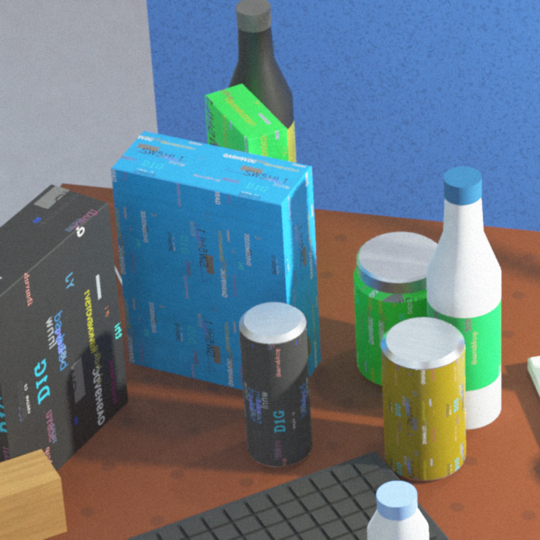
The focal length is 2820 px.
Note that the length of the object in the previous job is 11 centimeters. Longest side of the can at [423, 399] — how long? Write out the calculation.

Depth ≈ 225.1 cm
Edge pixels: (421, 317), (427, 481)
Apparent span = √((427 − 421)² + (481 − 317)²) = 164 px
True span = depth × apparent span ÷ focal length = 225.1 × 164 ÷ 2820 = 13.1 cm
